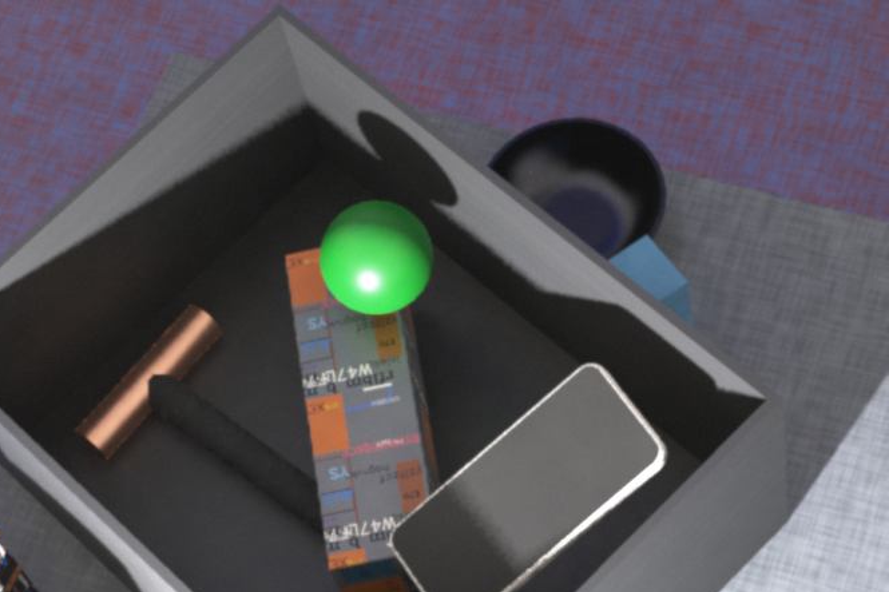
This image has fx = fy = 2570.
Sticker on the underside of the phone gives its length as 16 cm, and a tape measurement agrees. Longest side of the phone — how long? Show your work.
Actual span = 16.0 cm (given)
Answer: 16.0 cm
